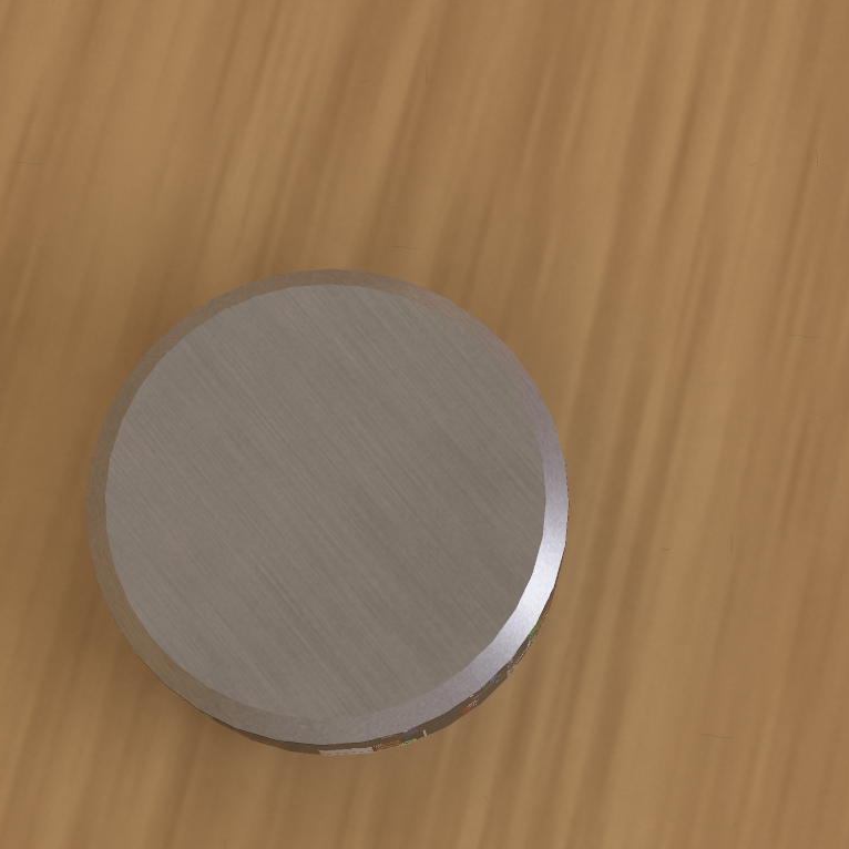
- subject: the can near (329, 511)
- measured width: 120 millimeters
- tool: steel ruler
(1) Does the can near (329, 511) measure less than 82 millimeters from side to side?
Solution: no
